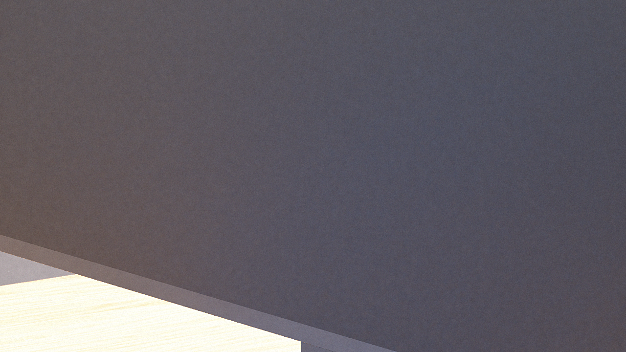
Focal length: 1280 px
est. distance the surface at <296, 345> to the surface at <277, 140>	27.9 cm.
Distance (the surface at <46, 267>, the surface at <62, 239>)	144.2 cm.
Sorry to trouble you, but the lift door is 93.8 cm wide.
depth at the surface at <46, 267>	205.3 cm.
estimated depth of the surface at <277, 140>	56.1 cm.
